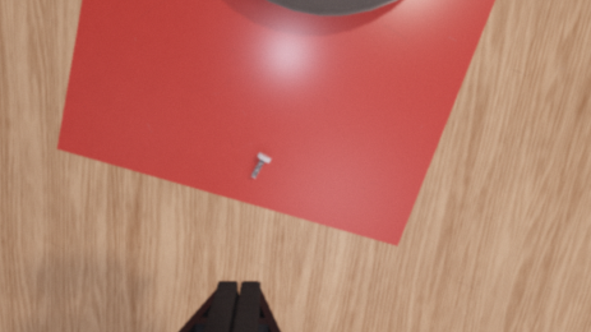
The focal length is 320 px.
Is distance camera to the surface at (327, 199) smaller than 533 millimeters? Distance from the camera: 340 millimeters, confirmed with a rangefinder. yes
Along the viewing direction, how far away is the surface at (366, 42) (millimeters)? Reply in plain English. 311 millimeters.
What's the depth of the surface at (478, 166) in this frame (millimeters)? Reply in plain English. 345 millimeters from the camera.
